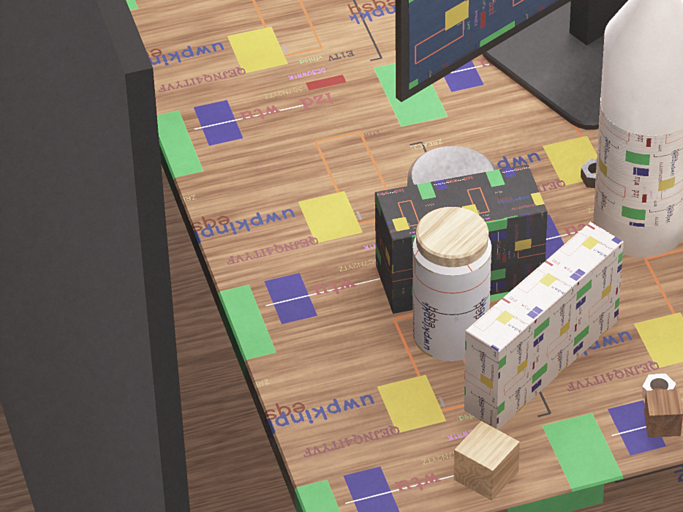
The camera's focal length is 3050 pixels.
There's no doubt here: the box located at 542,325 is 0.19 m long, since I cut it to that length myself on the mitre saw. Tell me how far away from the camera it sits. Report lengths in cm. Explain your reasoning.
Physical size = 19.0 cm (your figure)
Edges: (464, 395), (622, 252)
Size in the image = sqrt((622 - 464)^2 + (395 - 252)^2) = 213 px
Depth = focal length * physical size / size in the image = 3050 * 19.0 / 213 = 272.1 cm
